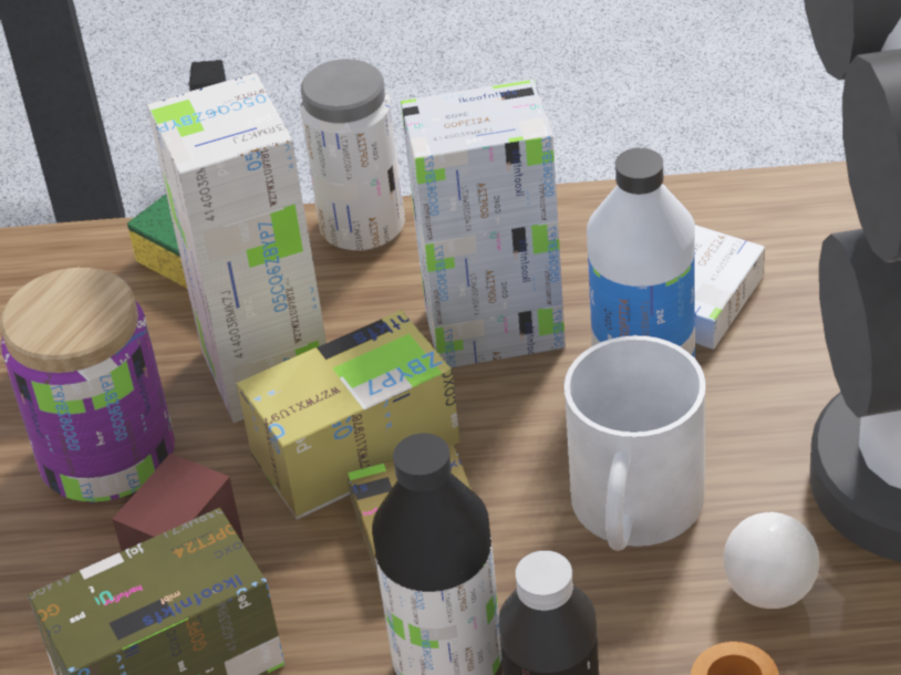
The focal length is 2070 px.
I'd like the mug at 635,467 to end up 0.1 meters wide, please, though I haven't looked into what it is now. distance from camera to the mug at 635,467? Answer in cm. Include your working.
Real size ≈ 8.2 cm
Endpoints: (568, 443), (704, 443)
Apparent size = 704 − 568 = 136 px
Distance from the camera = focal length × real size ÷ apparent size = 2070 × 8.2 ÷ 136 = 124.8 cm
